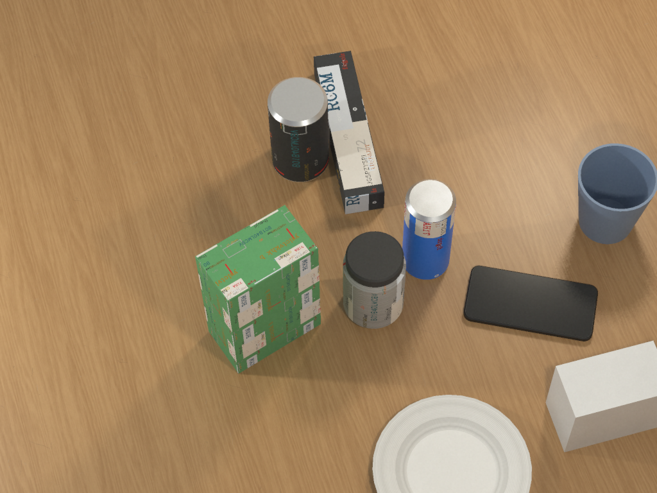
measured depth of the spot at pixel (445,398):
1.61 meters
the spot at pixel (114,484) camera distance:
1.58 meters
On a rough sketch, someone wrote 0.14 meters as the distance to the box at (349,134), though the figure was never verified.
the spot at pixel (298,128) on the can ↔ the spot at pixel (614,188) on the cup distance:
0.37 meters
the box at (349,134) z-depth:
1.75 meters
